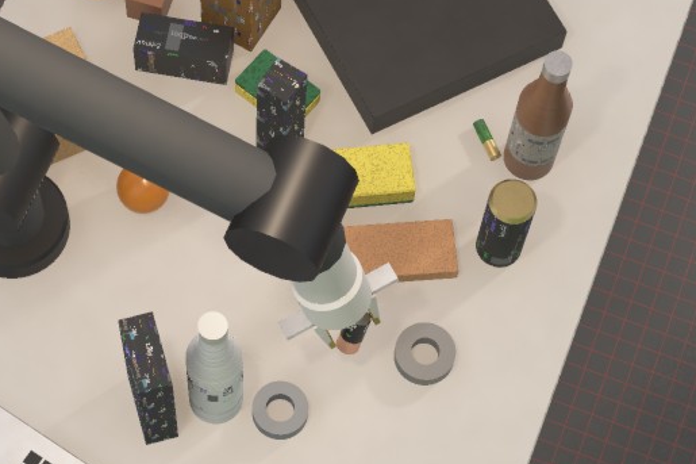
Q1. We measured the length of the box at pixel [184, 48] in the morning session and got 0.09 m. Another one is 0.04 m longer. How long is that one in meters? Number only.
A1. 0.13

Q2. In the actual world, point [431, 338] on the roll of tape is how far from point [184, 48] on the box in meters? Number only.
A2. 0.35

